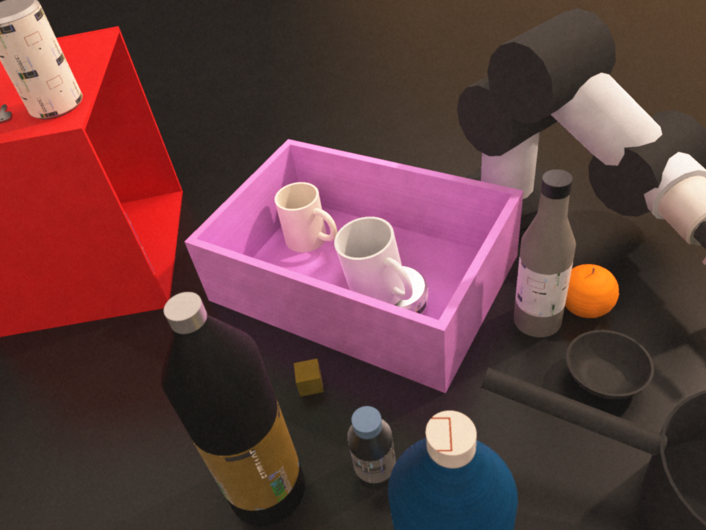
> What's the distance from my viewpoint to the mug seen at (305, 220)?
918 millimetres
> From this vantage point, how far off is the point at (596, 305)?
773 millimetres
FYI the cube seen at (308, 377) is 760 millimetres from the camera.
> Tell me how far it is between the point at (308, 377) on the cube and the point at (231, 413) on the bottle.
251 millimetres
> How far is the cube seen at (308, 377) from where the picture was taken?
760 millimetres
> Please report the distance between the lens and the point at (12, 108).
756 millimetres
